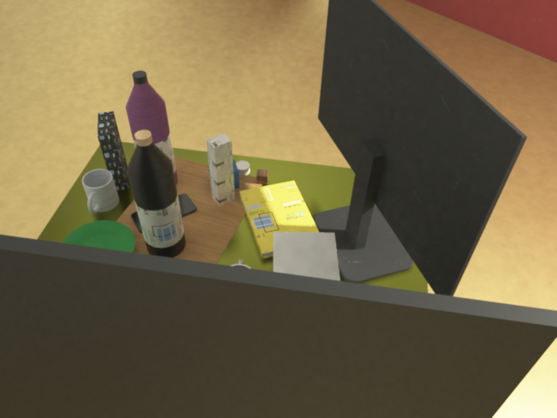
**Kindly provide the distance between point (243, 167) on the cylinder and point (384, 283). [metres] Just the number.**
0.478

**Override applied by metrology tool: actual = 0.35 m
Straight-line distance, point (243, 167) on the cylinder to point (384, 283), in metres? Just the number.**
0.35

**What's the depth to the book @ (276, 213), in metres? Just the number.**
0.871

